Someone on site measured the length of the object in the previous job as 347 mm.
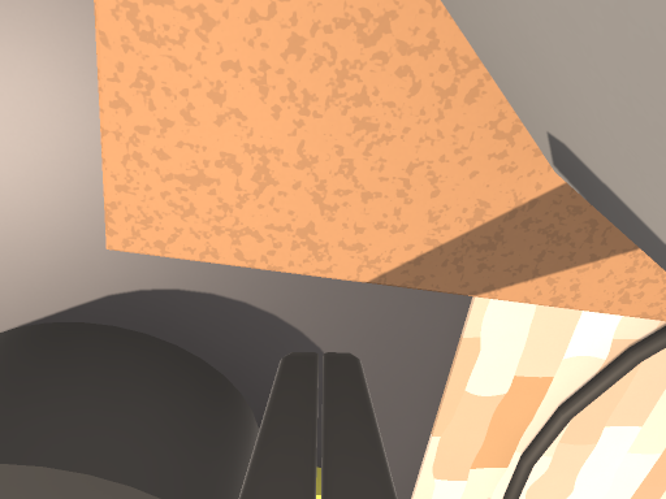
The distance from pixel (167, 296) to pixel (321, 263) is 75 mm.
